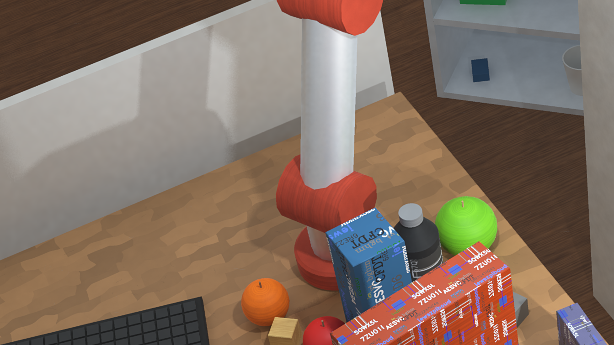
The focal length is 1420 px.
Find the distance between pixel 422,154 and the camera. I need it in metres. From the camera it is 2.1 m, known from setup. The camera is 2.1 m from pixel 422,154.
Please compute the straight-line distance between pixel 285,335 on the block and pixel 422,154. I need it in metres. I get 0.4 m.
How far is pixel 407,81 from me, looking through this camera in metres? Depth: 3.3 m.
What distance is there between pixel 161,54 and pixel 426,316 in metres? It comes to 0.8 m.
